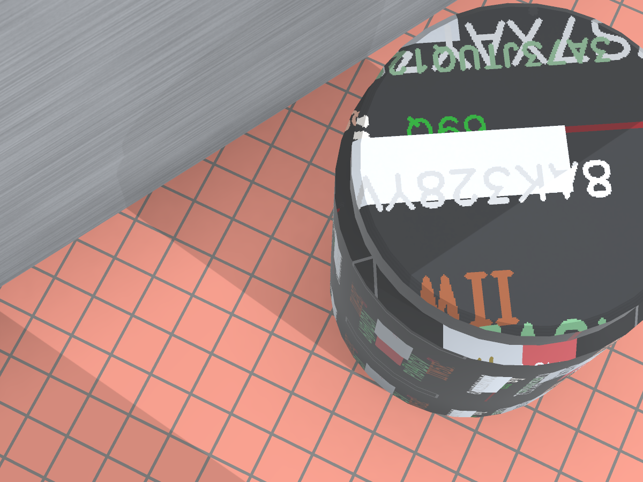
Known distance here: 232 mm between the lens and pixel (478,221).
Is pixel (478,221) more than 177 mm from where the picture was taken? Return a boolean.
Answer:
True
